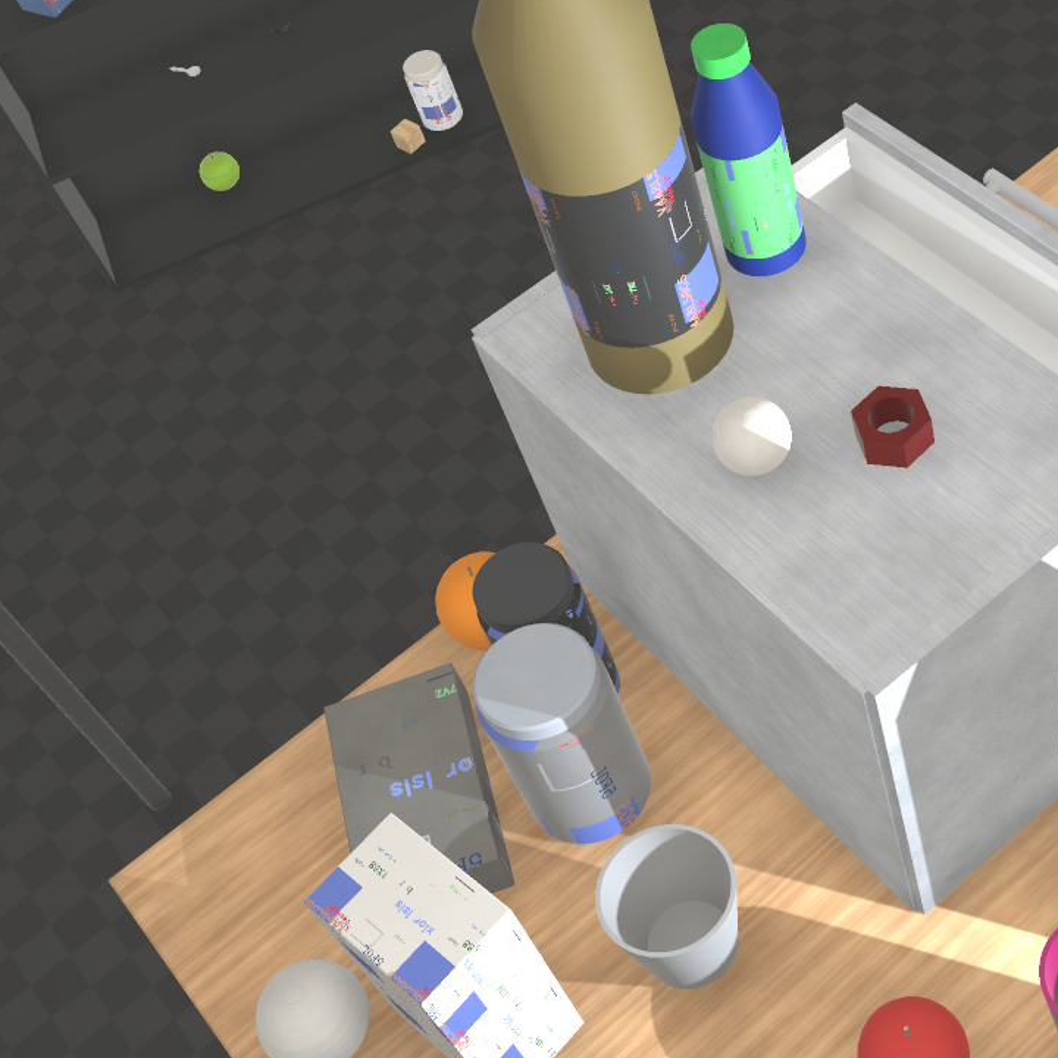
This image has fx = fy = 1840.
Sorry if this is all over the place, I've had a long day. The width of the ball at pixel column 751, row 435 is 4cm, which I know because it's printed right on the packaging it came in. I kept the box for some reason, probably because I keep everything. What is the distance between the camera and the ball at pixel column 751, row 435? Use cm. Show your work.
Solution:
Physical size ≈ 4.0 cm (your figure)
Edges: (713, 436), (791, 436)
Apparent size = 791 - 713 = 78 px
Distance = focal length · physical size / apparent size = 1840 · 4.0 / 78 = 94.4 cm
